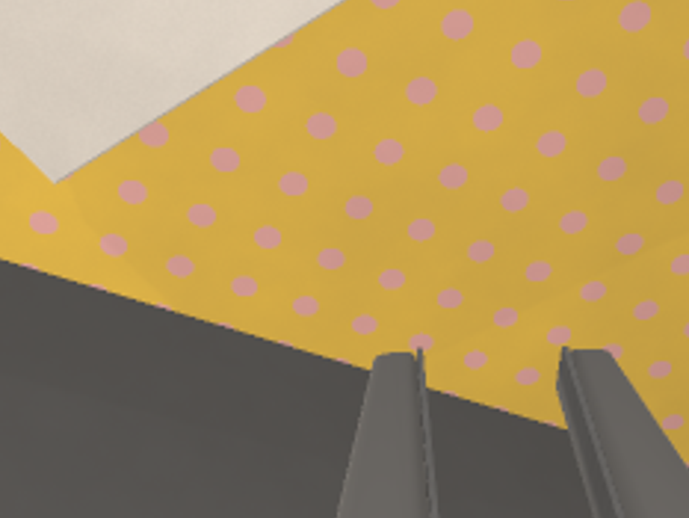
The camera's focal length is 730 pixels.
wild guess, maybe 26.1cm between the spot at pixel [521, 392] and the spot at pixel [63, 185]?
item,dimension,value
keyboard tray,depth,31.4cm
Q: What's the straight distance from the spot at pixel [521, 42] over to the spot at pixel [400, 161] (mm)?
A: 64
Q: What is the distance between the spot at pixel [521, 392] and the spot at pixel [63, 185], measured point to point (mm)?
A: 225
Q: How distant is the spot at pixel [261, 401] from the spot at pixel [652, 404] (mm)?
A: 390
